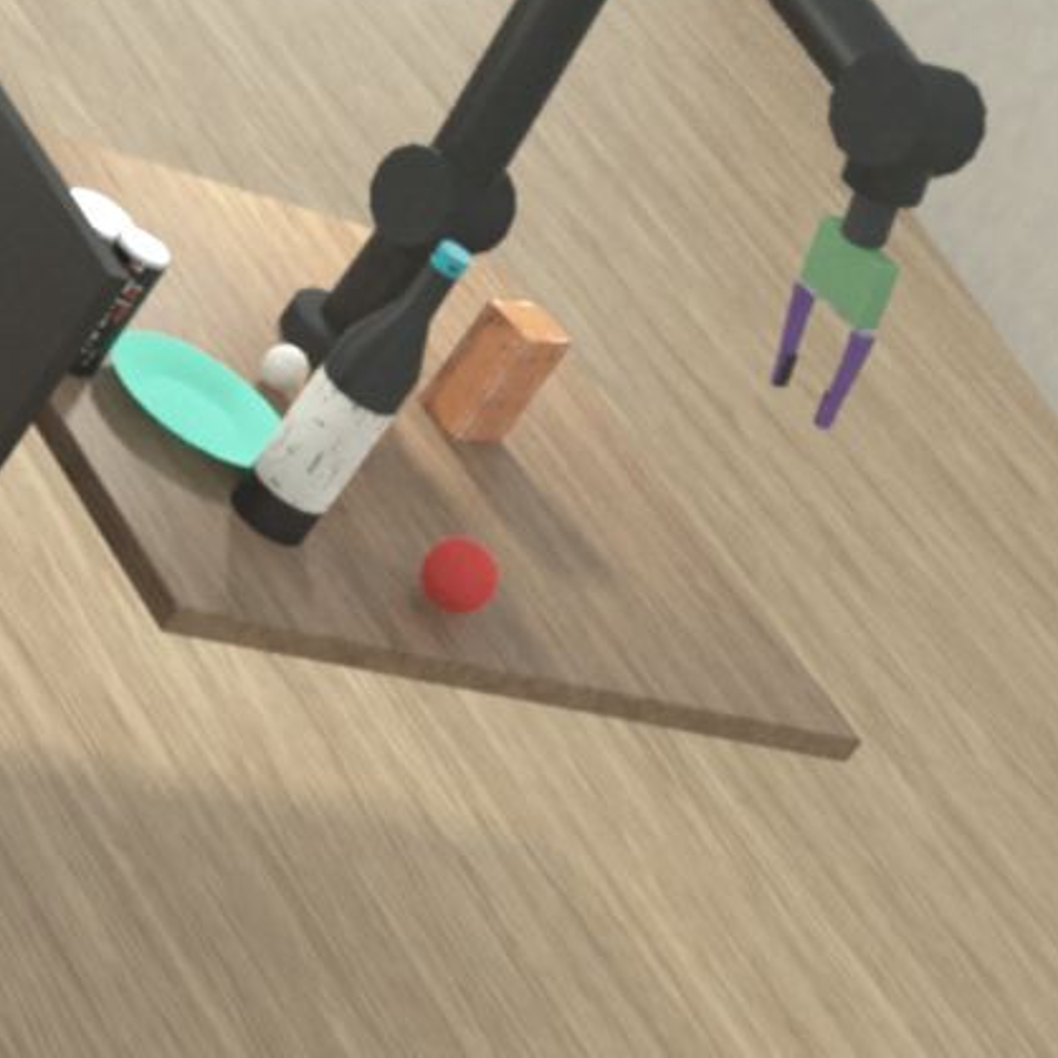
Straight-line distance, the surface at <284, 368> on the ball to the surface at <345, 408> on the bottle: 1 ft.
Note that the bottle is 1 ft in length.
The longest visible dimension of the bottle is 1 ft.
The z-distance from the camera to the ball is 12 ft.
